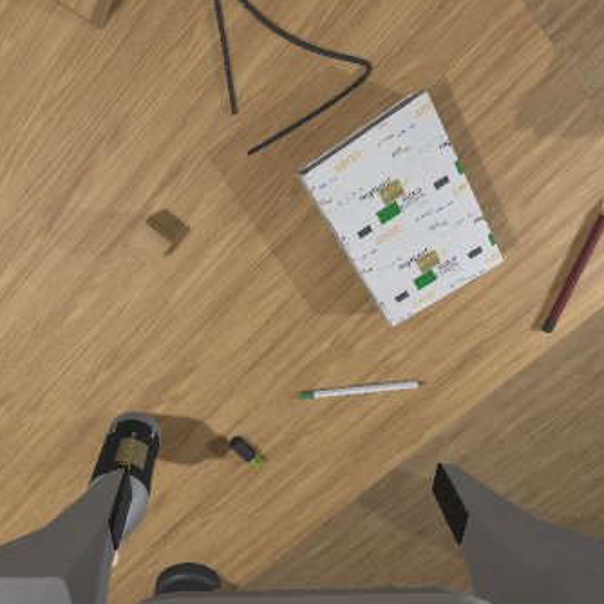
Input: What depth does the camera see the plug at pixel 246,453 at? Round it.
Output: Roughly 21 inches
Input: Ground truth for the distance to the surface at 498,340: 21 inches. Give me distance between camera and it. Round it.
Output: 21 inches
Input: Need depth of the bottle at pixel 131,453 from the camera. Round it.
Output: Roughly 17 inches
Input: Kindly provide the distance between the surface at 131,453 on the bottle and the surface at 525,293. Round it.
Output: Roughly 17 inches
